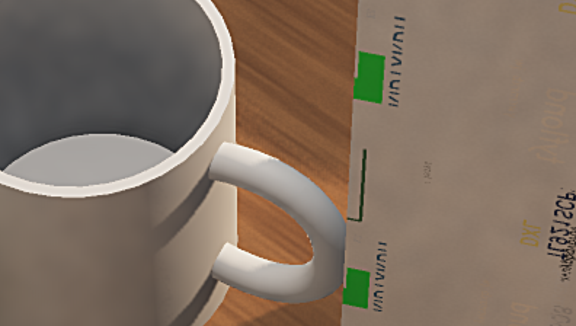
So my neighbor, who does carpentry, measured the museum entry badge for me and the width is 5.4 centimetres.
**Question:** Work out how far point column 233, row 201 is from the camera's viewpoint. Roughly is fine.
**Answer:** about 63 centimetres

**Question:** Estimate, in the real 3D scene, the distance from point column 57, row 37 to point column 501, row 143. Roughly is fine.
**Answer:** about 17 centimetres

